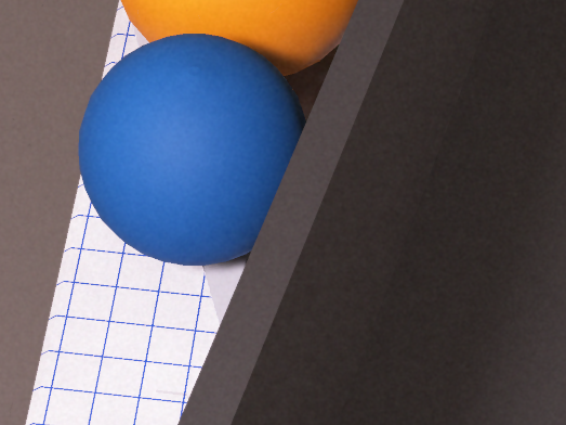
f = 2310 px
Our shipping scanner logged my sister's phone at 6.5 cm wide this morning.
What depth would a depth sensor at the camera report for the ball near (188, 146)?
About 54.2 cm.

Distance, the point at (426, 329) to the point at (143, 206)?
About 7.9 cm.

